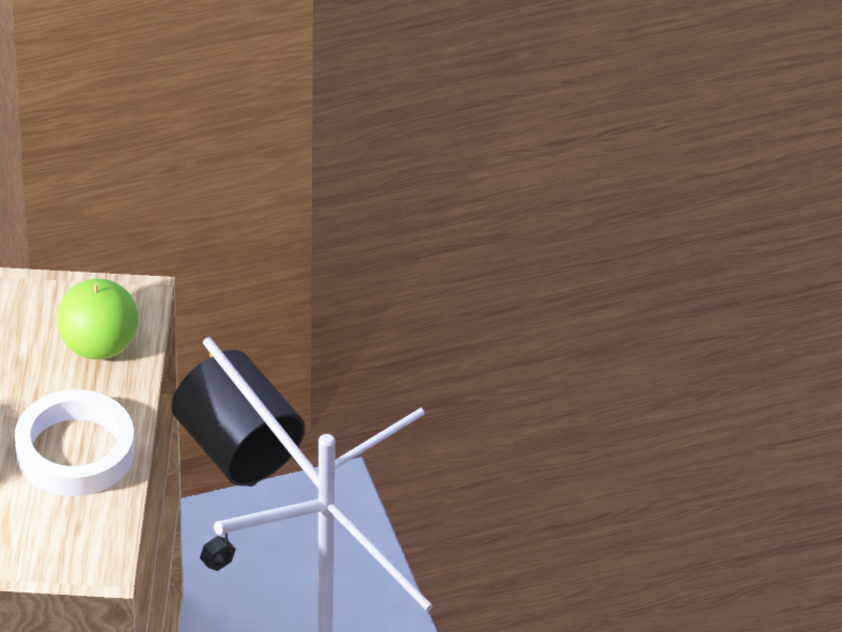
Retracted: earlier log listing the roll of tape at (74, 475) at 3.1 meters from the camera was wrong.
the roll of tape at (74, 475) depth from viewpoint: 3.7 meters
